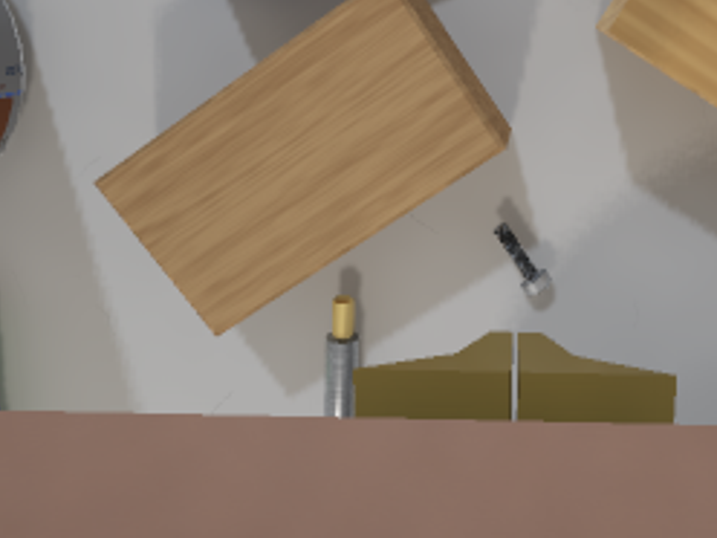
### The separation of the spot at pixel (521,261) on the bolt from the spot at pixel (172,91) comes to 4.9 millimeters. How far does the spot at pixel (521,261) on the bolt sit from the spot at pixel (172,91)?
4.9 millimeters can't be right. It looks like about 96 millimeters.

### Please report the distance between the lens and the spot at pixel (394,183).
approximately 168 millimeters

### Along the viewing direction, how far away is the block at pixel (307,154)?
approximately 170 millimeters

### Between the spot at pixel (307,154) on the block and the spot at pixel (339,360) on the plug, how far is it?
approximately 61 millimeters

